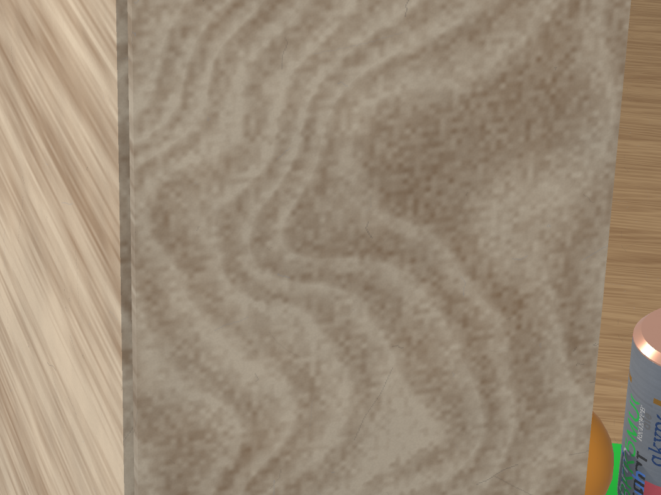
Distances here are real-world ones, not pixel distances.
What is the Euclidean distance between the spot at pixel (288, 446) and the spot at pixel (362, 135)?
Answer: 11.6 centimeters.
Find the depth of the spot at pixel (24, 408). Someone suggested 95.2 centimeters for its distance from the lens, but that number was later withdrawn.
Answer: 97.6 centimeters.
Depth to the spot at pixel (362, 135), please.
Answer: 76.8 centimeters.
